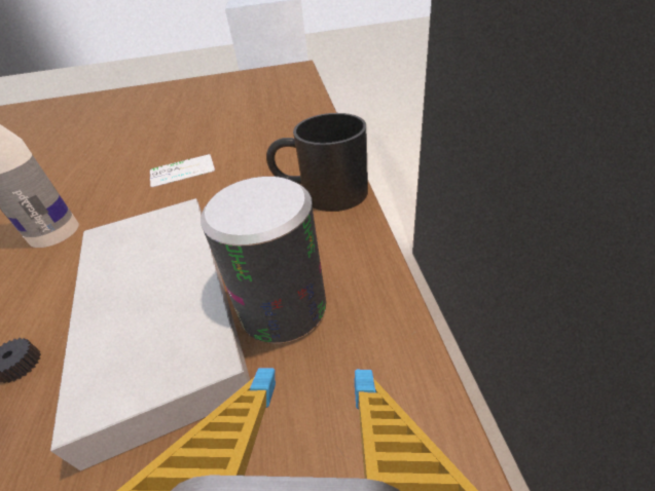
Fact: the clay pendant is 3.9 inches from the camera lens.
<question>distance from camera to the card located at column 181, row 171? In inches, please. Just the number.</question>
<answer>20.5</answer>
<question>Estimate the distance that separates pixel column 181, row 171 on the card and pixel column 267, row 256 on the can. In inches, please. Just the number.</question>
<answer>14</answer>
